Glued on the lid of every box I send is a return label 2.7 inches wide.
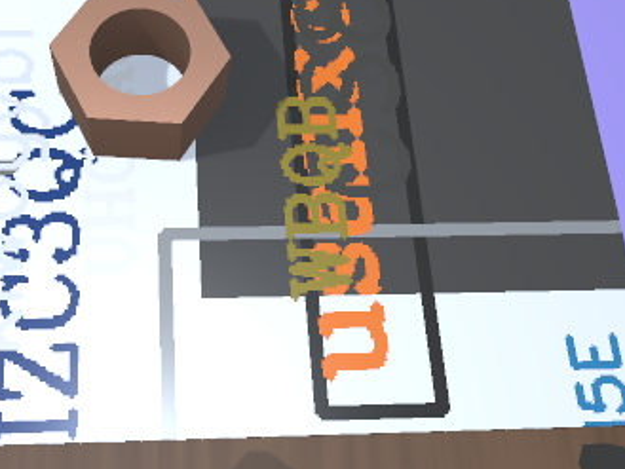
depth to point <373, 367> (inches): 8
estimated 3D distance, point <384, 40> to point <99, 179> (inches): 4
